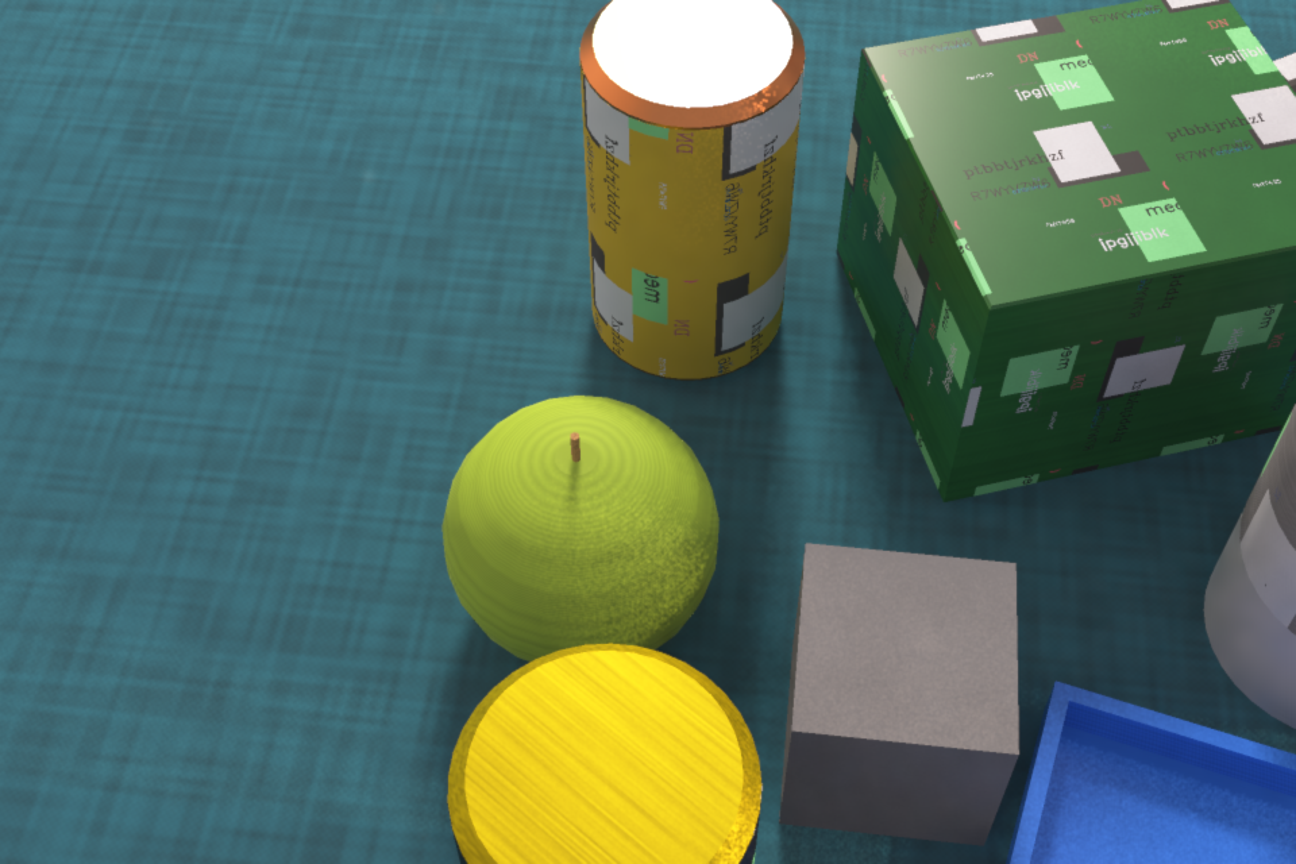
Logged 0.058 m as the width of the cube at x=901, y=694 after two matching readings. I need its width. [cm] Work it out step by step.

True size ≈ 5.8 cm (given)
No estimate is needed, so the answer is 5.8 cm.
